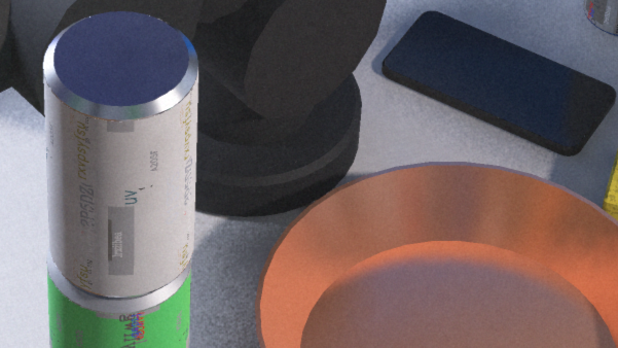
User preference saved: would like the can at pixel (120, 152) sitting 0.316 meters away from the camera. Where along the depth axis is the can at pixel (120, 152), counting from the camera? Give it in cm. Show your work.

Real span: about 13.2 cm
Edges: (120, 11), (120, 297)
Span in the image = 297 - 11 = 286 px
Focal length: about 2560 px
Depth = focal length * real span / span in the image = 2560 * 13.2 / 286 = 118.2 cm
